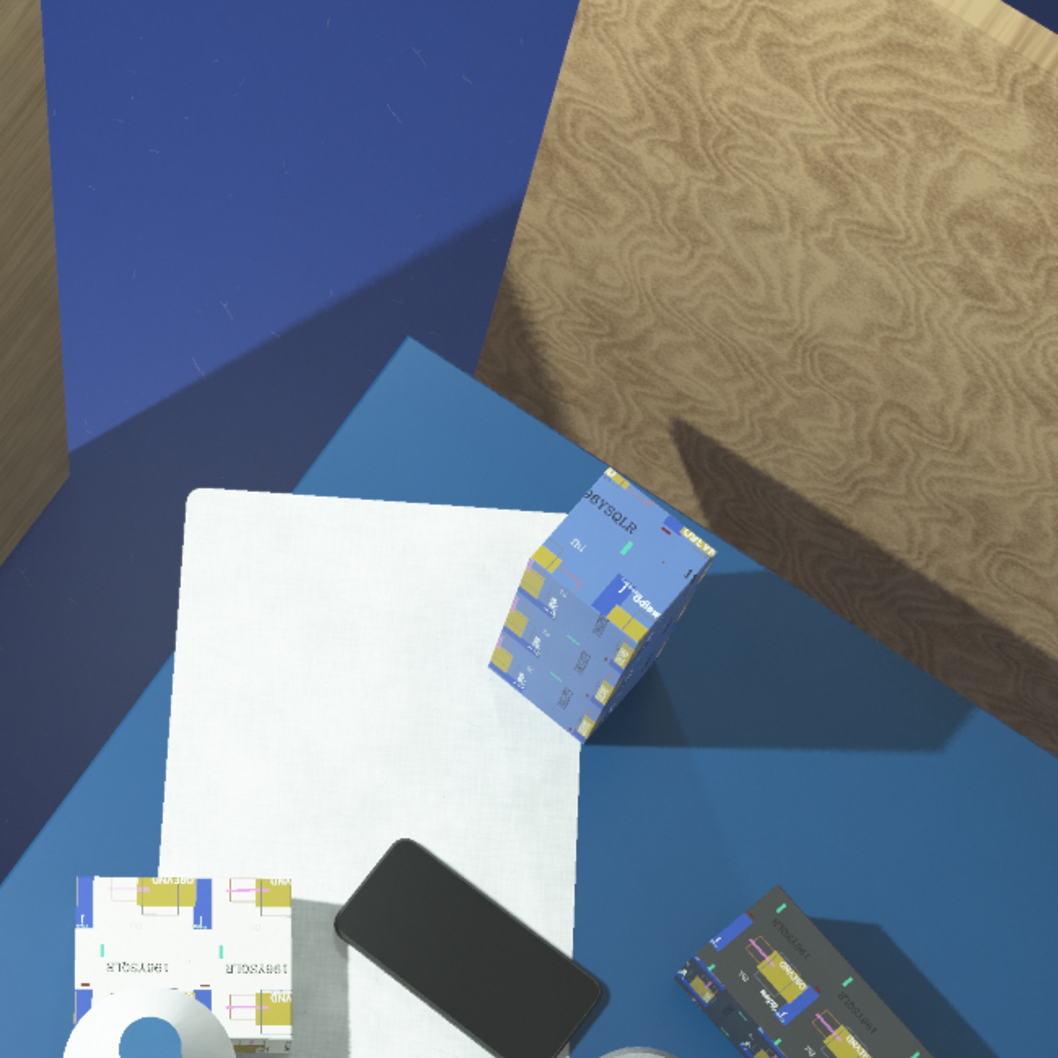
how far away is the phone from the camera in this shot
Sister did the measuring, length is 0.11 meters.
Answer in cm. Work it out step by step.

Real span ≈ 11.0 cm (from the question)
Opposite edges: (365, 879), (570, 1037)
Span in pixels = √((570 − 365)² + (1037 − 879)²) = 259 px
Focal length ≈ 3110 px
Distance = focal length × real span ÷ span in pixels = 3110 × 11.0 ÷ 259 = 132.1 cm
